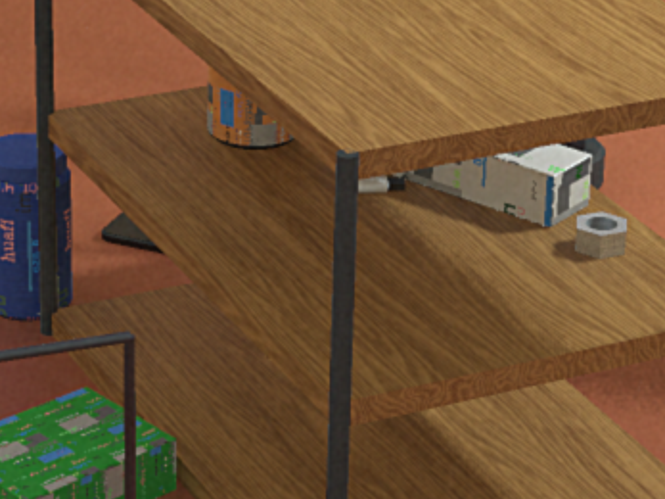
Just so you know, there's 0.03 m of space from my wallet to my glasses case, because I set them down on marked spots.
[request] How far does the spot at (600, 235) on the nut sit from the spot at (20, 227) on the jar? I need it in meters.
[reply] 0.47 m
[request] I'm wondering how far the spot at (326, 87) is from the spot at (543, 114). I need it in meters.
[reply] 0.13 m
